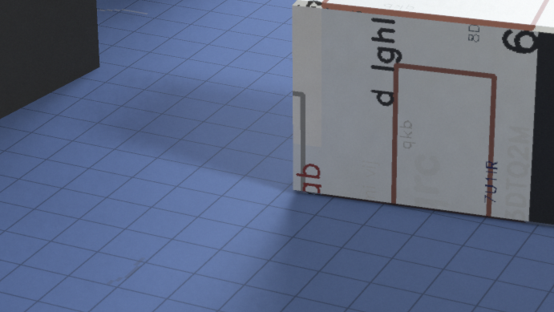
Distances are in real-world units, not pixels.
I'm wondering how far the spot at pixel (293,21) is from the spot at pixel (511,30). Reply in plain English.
Looks like 38 mm.

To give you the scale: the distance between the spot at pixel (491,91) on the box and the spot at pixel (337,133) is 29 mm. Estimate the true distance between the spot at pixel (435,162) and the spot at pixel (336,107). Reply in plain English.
It comes to 20 mm.

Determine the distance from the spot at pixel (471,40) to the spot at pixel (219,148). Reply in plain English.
62 mm

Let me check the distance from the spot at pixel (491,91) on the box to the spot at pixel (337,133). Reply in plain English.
29 mm, going by the figure you gave.

